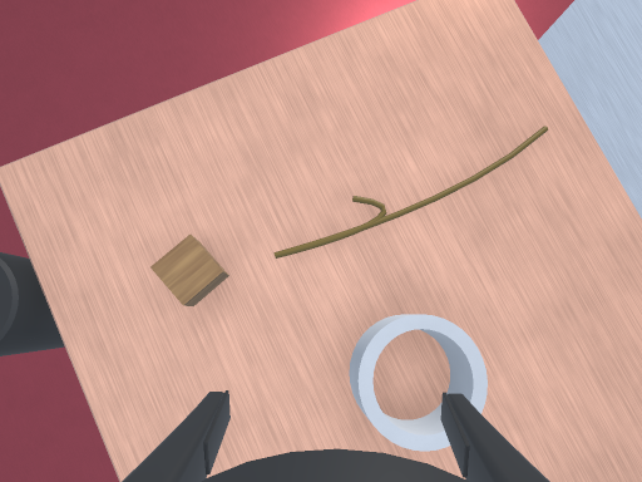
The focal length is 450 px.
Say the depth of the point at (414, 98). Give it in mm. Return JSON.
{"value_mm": 423}
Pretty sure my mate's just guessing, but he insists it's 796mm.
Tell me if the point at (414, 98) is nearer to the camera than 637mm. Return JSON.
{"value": true}
